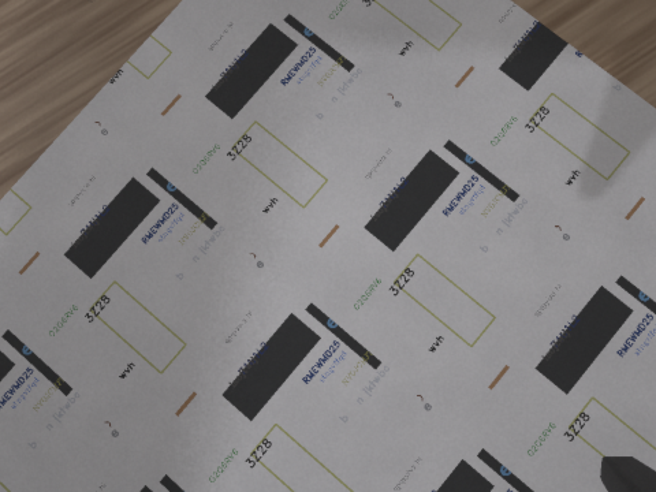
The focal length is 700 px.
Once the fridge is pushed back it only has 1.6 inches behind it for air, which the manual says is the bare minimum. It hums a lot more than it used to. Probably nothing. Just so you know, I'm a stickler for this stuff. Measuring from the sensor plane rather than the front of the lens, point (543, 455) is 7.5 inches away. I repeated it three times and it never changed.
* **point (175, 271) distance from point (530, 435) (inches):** 4.3
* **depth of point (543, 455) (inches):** 7.5
